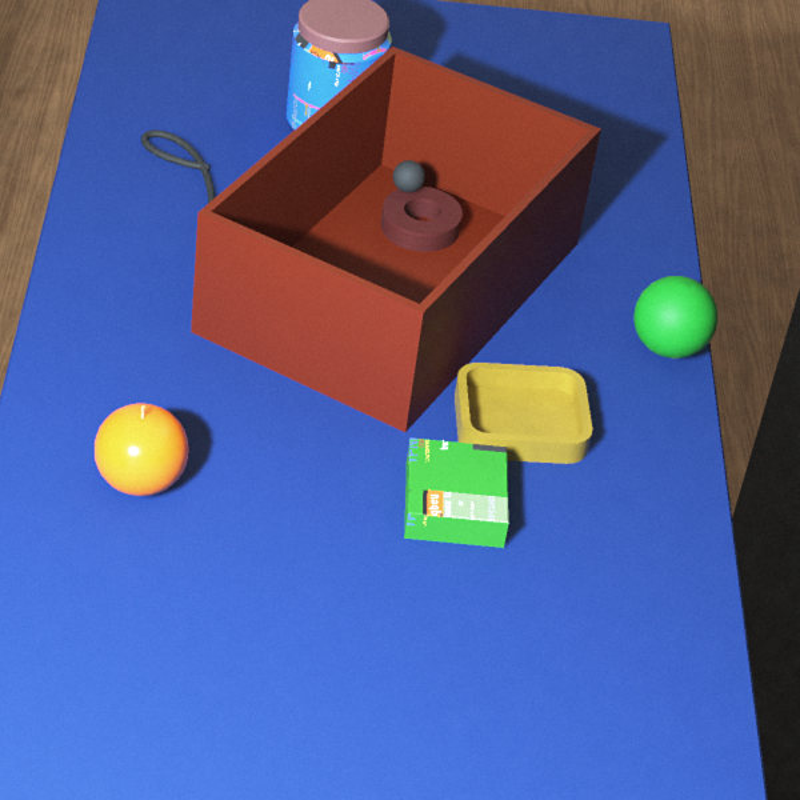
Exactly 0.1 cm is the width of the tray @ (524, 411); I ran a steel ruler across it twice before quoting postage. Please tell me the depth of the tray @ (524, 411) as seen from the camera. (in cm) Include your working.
0.1 cm can't be right, so I'll go by the picture.
Real span: about 10.3 cm
Edge pixels: (456, 409), (590, 416)
Span in the image = sqrt((590 - 456)^2 + (416 - 409)^2) = 134 px
Focal length: about 2180 px
Distance = focal length * real span / span in the image = 2180 * 10.3 / 134 = 167.6 cm
